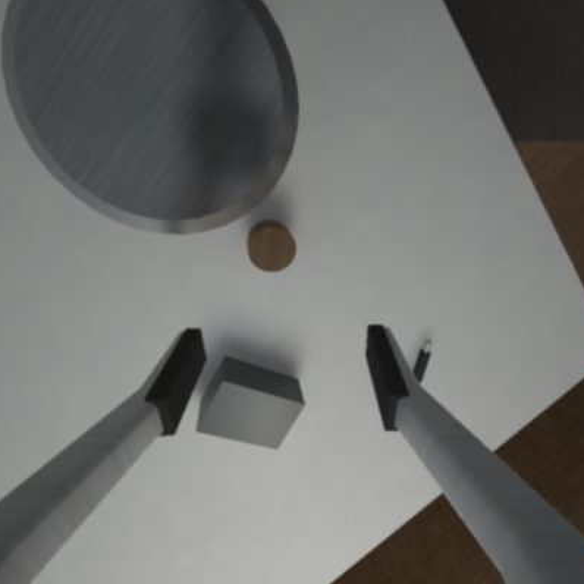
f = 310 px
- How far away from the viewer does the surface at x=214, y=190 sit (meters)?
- The camera is 0.065 metres from the surface at x=214, y=190.
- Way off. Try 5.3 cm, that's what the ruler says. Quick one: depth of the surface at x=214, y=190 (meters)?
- Depth: 0.053 metres.
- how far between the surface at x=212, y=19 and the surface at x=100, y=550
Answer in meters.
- I get 0.322 metres.
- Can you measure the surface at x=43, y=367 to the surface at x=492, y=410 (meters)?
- It comes to 0.314 metres.
